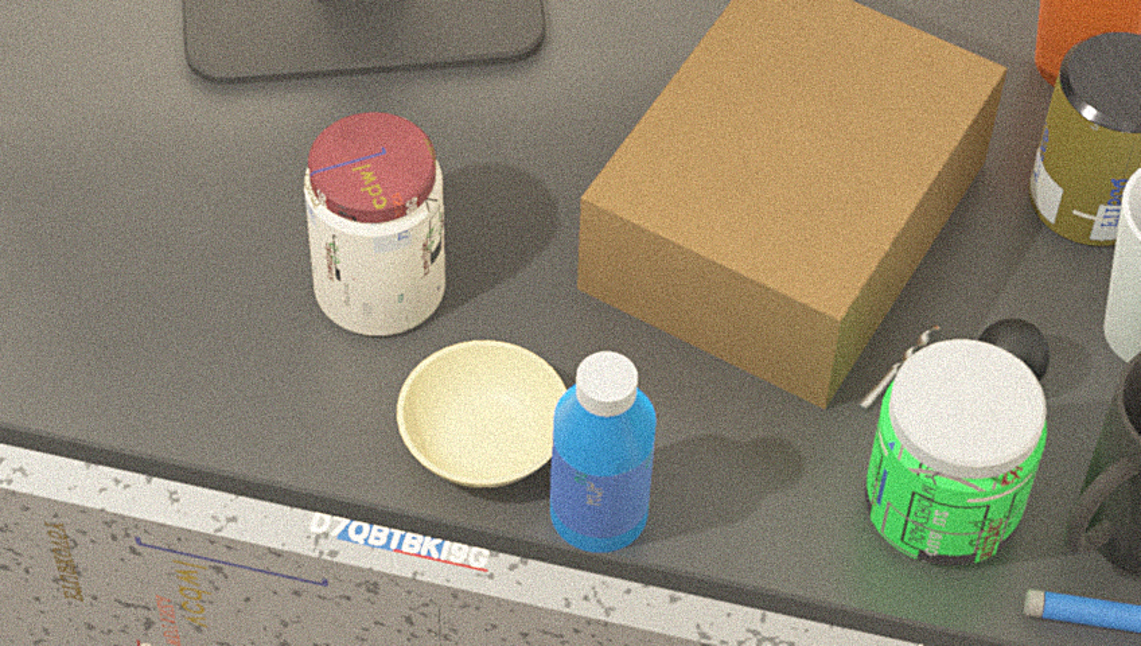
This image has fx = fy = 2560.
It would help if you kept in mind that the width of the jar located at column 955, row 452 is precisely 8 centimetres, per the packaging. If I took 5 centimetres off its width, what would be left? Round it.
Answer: 3 centimetres.
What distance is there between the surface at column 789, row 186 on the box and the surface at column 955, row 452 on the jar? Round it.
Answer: 19 centimetres.
